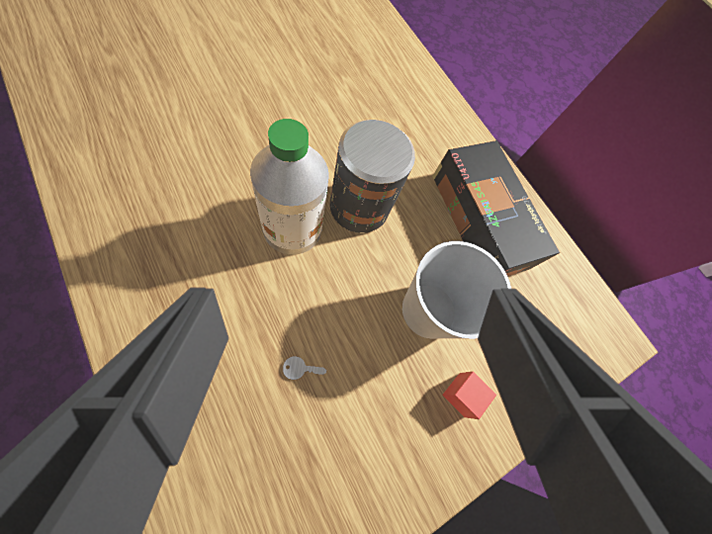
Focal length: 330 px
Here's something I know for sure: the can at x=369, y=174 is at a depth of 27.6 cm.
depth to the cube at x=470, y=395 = 29.7 cm.
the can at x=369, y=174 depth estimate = 27.6 cm.
